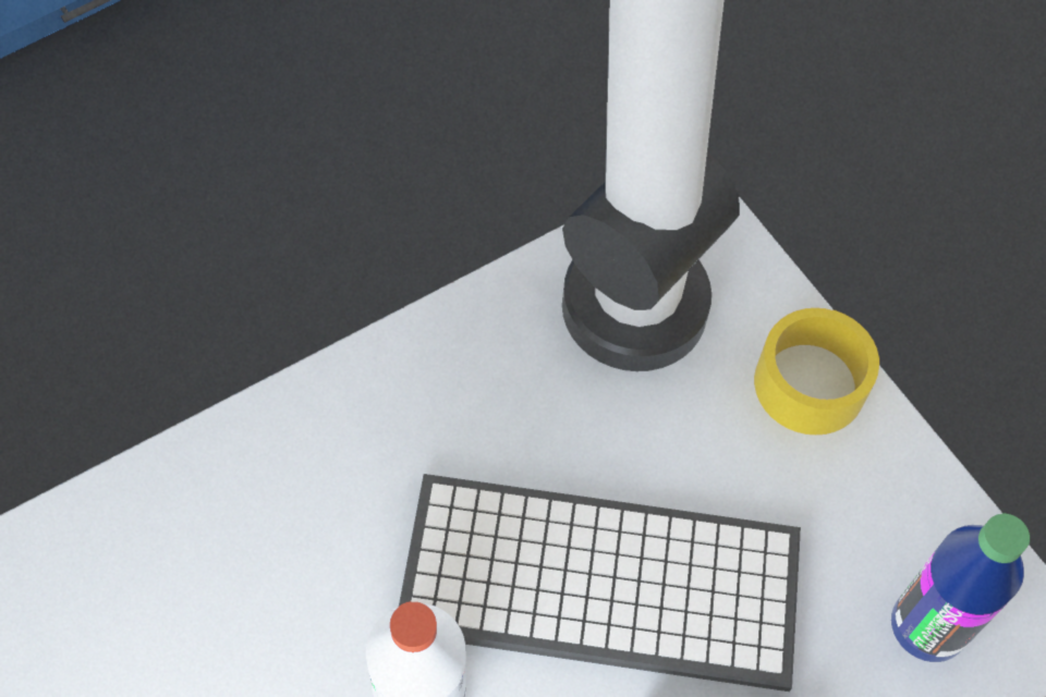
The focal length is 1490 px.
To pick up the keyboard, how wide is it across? 5.1 inches.
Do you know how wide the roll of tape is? 3.6 inches.
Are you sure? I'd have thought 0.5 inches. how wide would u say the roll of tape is 3.6 inches.
